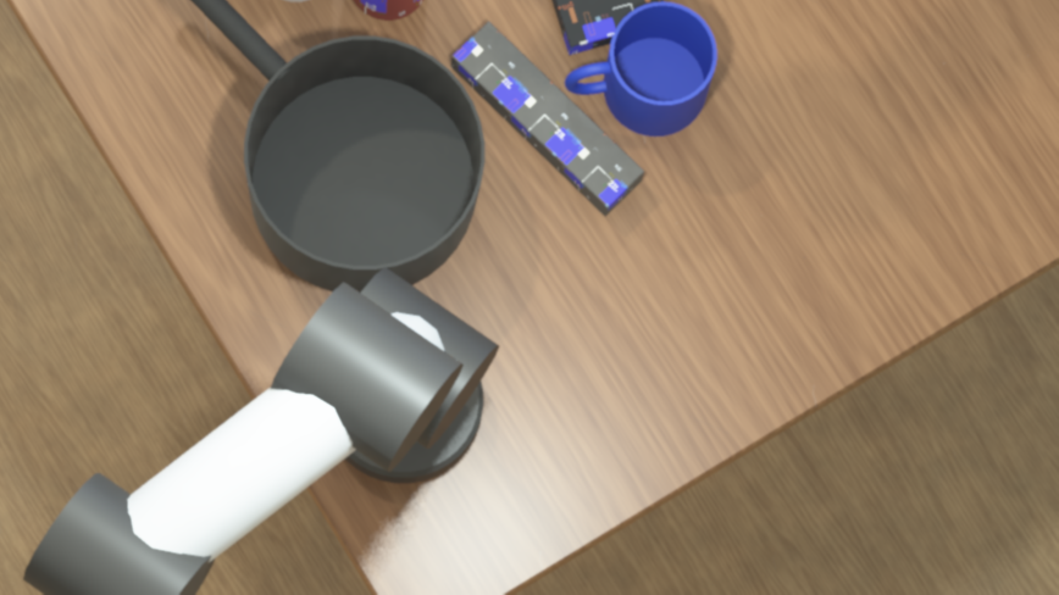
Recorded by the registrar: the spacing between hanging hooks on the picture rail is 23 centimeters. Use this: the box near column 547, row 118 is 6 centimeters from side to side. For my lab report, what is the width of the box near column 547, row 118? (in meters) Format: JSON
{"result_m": 0.06}
